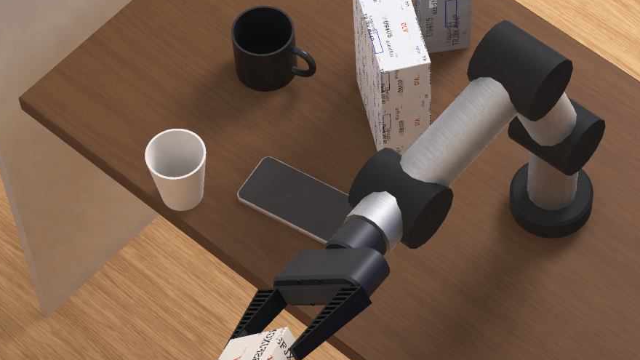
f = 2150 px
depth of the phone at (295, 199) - 9.1 feet.
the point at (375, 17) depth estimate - 8.7 feet.
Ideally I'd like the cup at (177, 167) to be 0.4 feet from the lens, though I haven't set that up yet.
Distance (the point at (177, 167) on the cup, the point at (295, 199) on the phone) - 0.5 feet.
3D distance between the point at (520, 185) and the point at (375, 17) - 1 foot.
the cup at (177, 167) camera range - 9.2 feet.
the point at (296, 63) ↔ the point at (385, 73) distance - 1 foot.
